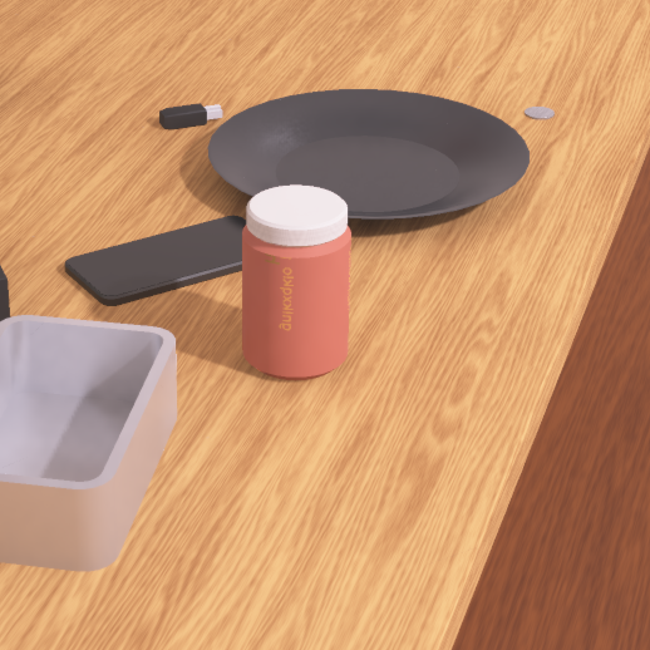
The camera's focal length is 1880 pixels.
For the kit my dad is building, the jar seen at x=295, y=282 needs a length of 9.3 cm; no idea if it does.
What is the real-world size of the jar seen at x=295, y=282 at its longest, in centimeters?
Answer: about 12.5 cm
